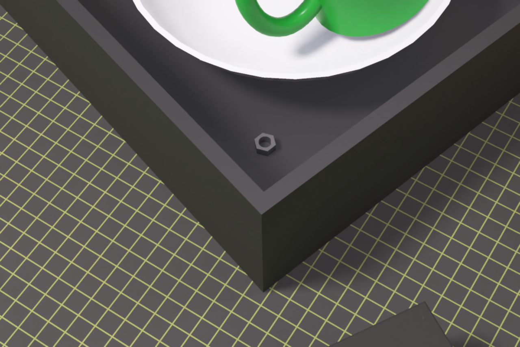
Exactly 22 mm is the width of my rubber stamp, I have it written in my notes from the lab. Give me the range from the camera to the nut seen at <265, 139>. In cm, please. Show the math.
Real span ≈ 1.0 cm
Edge pixels: (255, 147), (274, 141)
Span in the image = √((274 − 255)² + (147 − 141)²) = 20 px
Focal length ≈ 940 px
Depth = focal length × real span ÷ span in the image = 940 × 1.0 ÷ 20 = 47.0 cm
